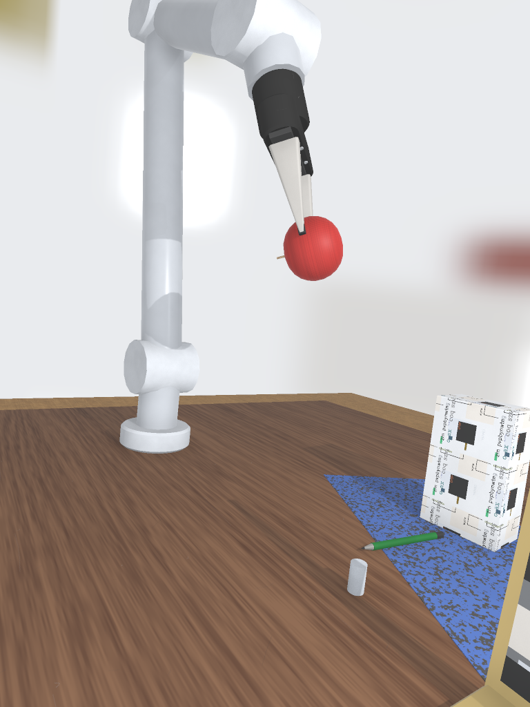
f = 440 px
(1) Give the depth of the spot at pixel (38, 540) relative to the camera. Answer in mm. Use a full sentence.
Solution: Along the camera's viewing axis, the spot at pixel (38, 540) is 442 millimeters out.
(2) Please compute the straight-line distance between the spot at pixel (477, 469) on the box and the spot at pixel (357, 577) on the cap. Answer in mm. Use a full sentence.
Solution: The direct distance between the spot at pixel (477, 469) on the box and the spot at pixel (357, 577) on the cap works out to 226 millimeters.
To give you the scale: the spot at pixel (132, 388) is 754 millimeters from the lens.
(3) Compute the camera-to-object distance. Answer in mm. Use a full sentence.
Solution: Relative to the camera, the spot at pixel (132, 388) sits at a depth of 754 millimeters.
